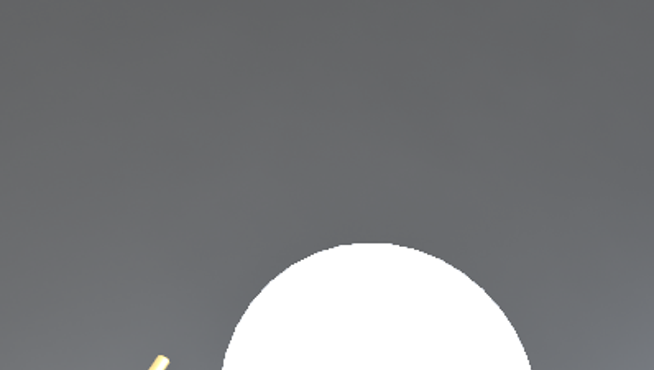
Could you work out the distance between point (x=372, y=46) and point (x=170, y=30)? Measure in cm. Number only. 6.4
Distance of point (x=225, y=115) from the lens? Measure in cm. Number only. 24
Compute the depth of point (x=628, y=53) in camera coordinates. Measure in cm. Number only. 29.6
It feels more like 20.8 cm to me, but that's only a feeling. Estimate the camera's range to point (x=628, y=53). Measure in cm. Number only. 29.6
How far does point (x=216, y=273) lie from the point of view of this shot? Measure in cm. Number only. 21.8
